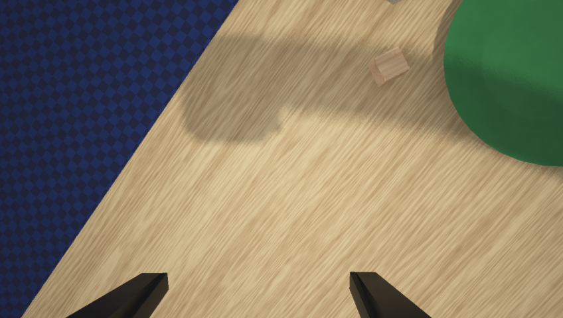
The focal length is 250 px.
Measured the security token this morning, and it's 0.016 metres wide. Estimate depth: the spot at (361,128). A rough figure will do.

Along the camera's viewing axis, the spot at (361,128) is 0.33 metres out.

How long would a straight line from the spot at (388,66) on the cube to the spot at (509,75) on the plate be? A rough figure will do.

The segment joining the spot at (388,66) on the cube and the spot at (509,75) on the plate has a length of 0.15 metres.

